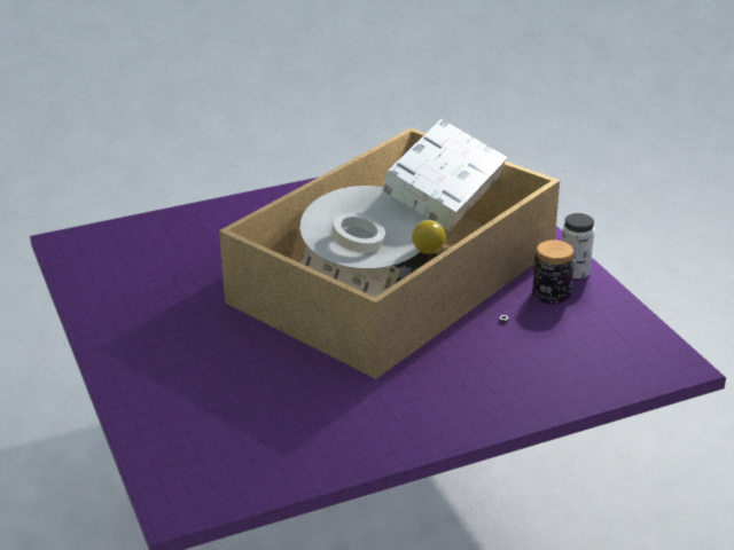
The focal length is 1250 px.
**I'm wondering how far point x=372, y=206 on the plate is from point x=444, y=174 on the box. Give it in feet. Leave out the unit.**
0.5

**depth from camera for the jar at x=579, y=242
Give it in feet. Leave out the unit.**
8.3

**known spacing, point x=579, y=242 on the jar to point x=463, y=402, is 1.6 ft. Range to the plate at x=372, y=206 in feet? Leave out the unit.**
8.5

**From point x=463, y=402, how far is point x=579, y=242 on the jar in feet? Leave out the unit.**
1.6

